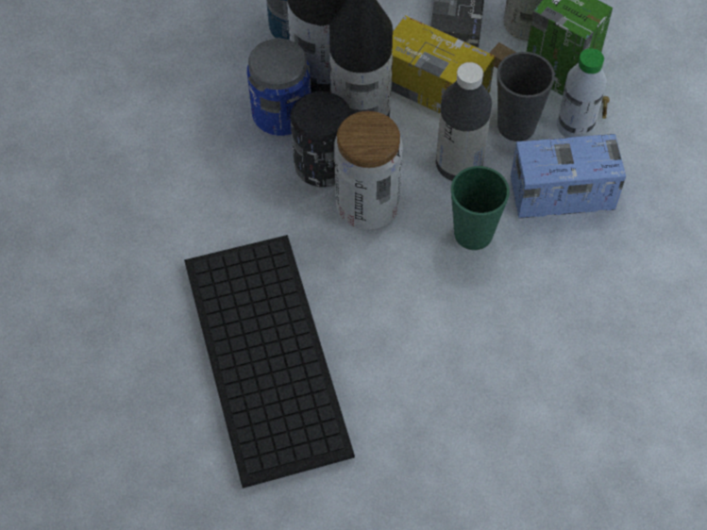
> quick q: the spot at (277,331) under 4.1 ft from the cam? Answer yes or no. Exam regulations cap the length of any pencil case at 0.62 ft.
no
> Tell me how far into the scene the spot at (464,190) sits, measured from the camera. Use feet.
5.1 ft
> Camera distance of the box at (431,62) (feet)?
5.4 ft
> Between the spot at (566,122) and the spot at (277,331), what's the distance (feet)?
1.5 ft
